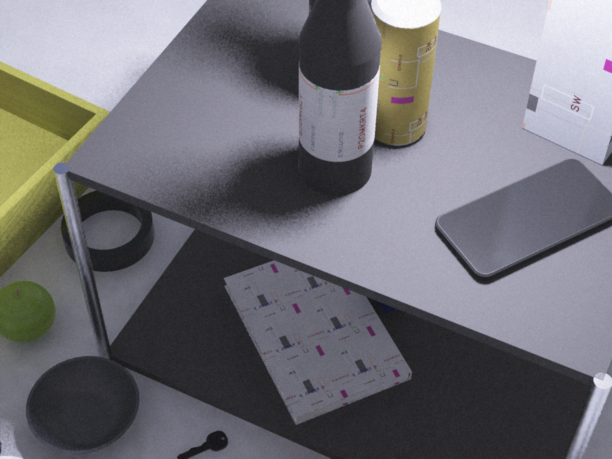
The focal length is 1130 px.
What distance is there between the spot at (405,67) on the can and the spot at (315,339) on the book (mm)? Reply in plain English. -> The distance is about 355 mm.
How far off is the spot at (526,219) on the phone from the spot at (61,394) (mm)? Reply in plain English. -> The distance is about 498 mm.
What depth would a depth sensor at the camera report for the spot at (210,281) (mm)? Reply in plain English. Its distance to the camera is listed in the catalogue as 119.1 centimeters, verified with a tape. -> Based on your figure, 1191 mm.
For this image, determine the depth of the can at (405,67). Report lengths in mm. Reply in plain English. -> 870 mm from the camera.
